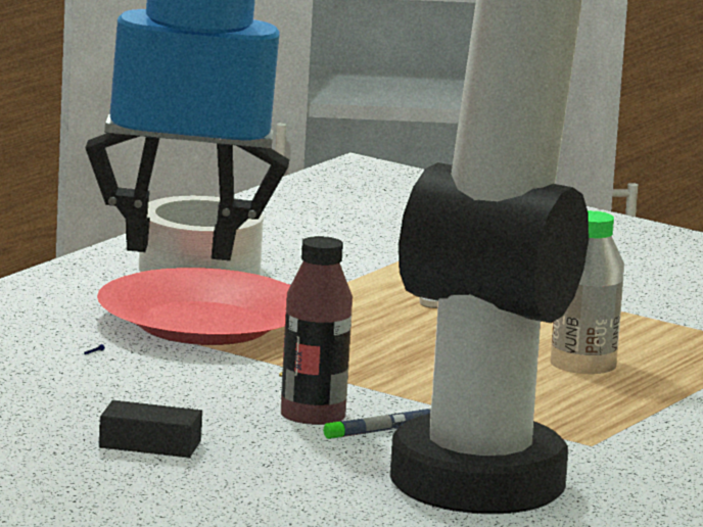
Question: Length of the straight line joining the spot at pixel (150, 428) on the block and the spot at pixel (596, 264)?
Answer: about 0.4 meters

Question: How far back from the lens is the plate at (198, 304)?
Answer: about 3.2 meters

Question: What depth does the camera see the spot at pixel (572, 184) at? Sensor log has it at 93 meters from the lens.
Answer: 93 meters can't be right. It looks like about 4.5 meters.

